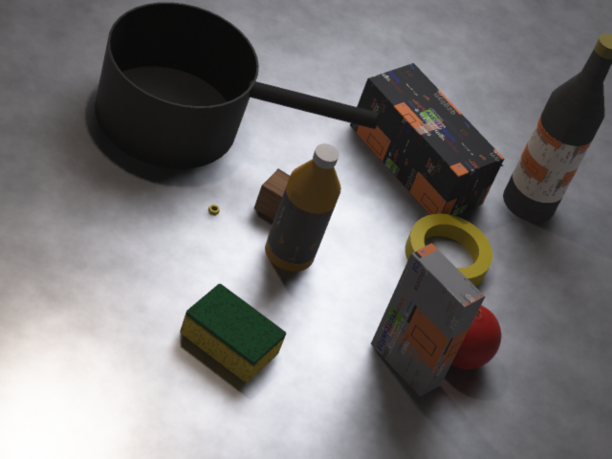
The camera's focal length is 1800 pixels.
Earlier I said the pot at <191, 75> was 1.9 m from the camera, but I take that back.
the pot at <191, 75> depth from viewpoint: 2.5 m.
